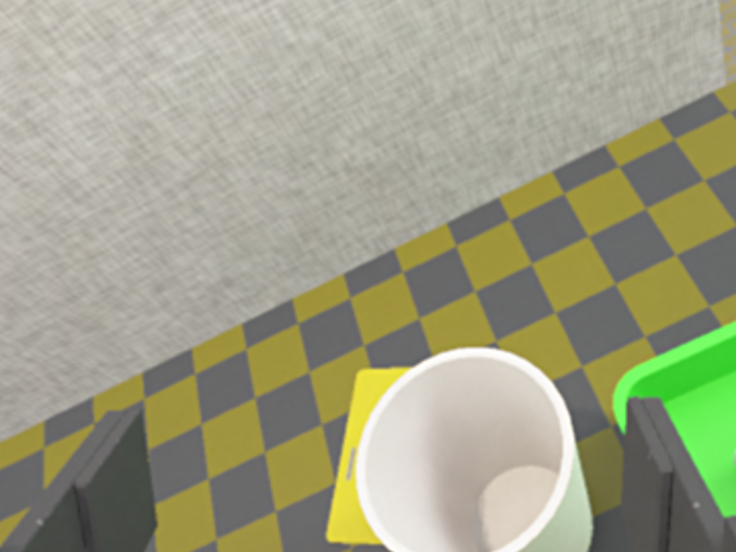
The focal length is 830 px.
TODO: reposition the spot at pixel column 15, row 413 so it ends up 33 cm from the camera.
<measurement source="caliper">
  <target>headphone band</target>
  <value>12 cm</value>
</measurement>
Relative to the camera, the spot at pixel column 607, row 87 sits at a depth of 87 cm.
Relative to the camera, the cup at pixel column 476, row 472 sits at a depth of 36 cm.
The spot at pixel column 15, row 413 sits 106 cm from the camera.
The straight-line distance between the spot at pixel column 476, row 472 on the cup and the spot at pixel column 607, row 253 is 13 cm.
